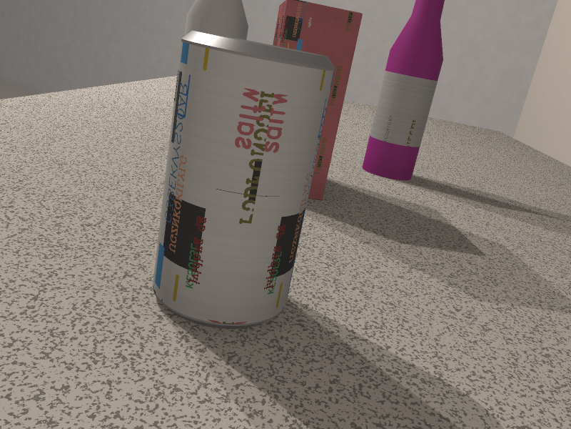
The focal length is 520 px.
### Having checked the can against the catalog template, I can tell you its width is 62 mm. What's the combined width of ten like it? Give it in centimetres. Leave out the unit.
62

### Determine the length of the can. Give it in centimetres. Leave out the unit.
11.9

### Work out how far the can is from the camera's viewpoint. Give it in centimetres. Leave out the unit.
20.4

